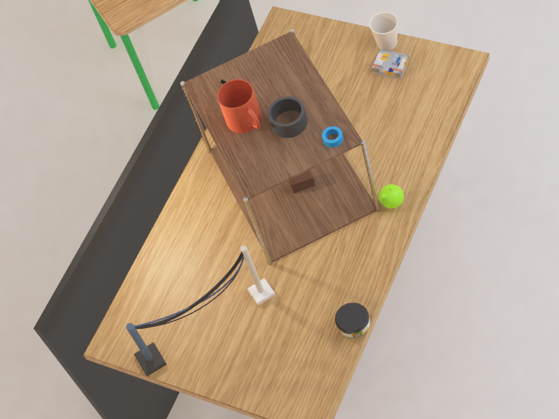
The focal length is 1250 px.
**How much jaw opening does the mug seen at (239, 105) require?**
about 0.3 ft

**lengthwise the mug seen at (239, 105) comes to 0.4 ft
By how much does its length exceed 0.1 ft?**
0.3 ft

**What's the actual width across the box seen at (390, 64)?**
about 0.3 ft

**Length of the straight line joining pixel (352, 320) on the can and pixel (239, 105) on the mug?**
about 1.8 ft

